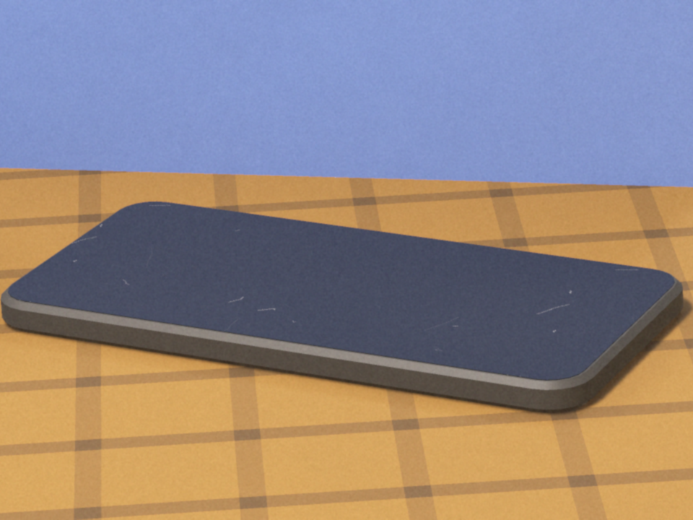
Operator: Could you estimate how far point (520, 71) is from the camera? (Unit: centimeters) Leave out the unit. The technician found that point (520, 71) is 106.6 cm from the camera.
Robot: 106.6
